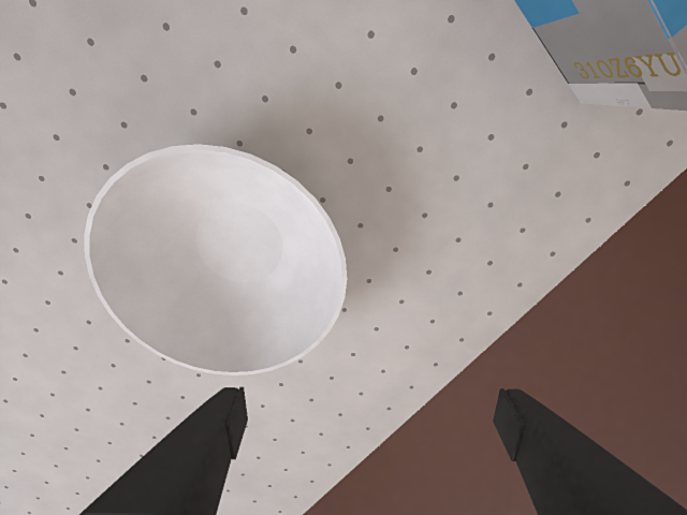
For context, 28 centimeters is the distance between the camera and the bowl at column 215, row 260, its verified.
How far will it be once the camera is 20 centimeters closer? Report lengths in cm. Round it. 8 centimeters.
